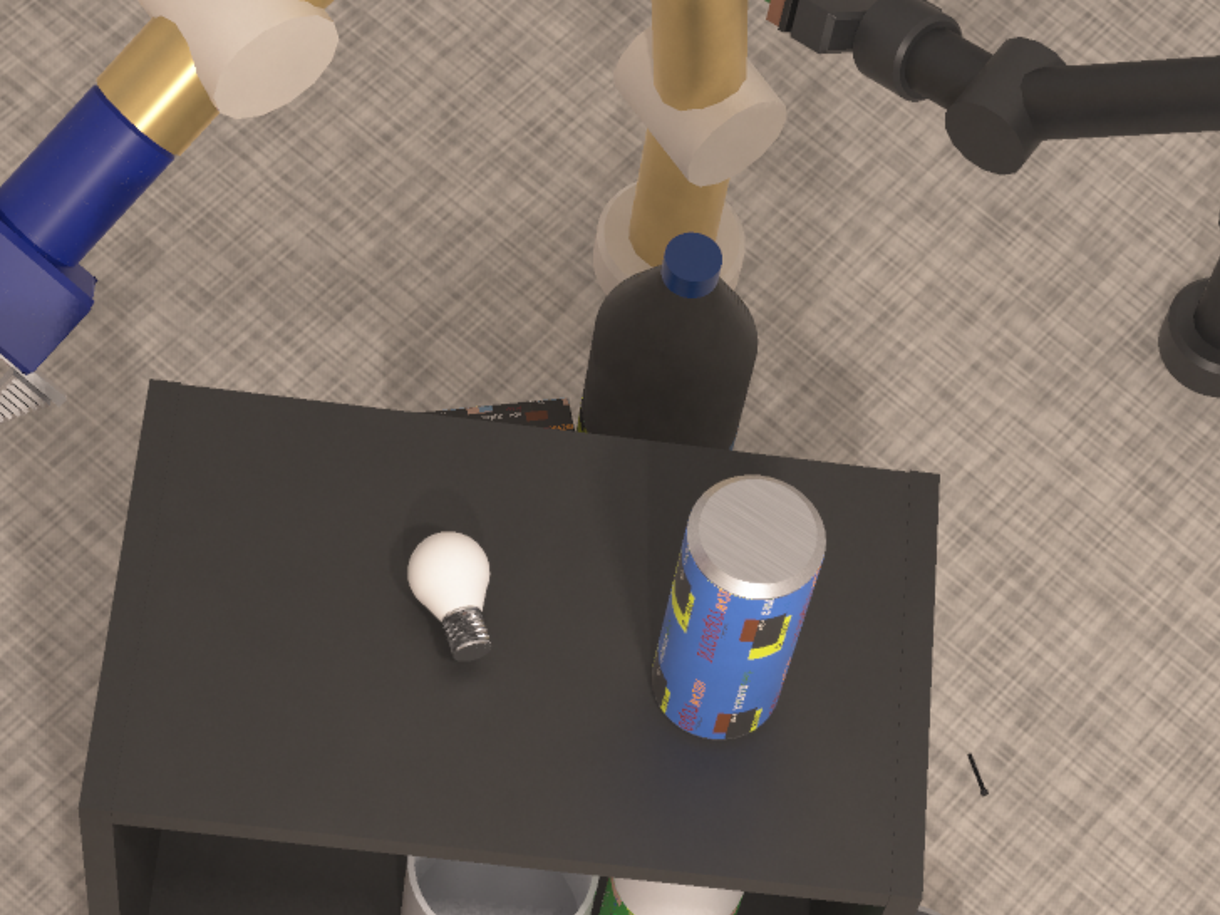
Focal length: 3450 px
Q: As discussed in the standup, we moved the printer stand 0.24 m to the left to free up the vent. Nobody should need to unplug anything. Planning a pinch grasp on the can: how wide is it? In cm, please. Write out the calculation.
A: Depth: about 132.1 cm
Edges: (672, 587), (800, 627)
Apparent span = sqrt((800 - 672)^2 + (627 - 587)^2) = 134 px
Physical span = depth * apparent span / focal length = 132.1 * 134 / 3450 = 5.1 cm
